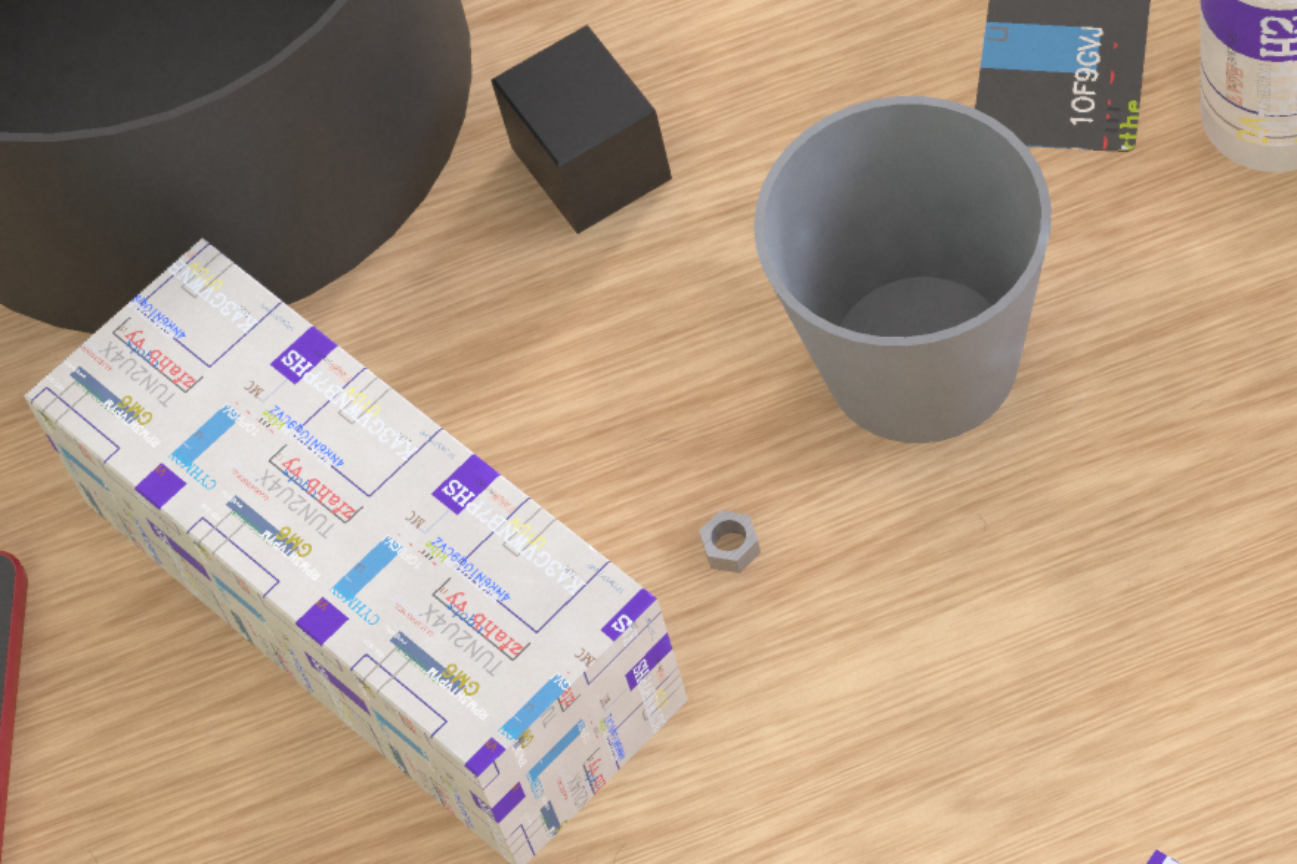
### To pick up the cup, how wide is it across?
around 8.7 cm

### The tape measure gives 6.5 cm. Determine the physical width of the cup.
6.5 cm

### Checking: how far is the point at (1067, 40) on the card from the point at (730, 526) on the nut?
around 15.7 cm

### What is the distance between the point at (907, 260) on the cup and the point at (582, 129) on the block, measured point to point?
around 8.2 cm

